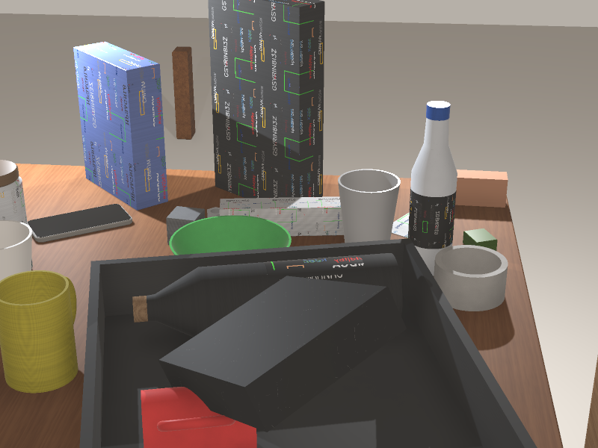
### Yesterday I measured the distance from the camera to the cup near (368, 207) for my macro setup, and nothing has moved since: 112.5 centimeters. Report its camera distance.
112.5 centimeters

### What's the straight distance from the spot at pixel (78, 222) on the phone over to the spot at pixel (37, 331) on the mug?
36.4 centimeters

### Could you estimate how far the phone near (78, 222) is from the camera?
124 centimeters

